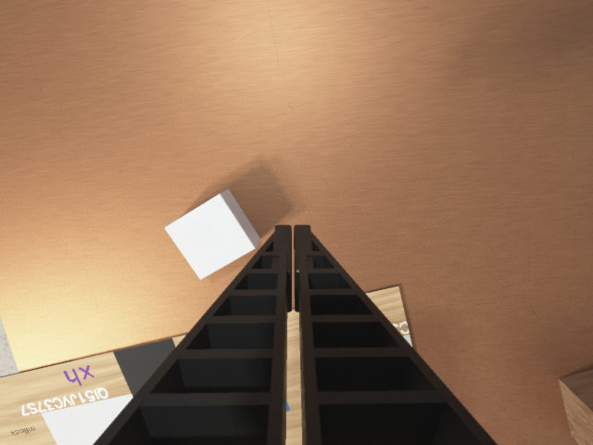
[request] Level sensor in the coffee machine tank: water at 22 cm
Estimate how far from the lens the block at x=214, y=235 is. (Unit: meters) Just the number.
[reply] 0.22
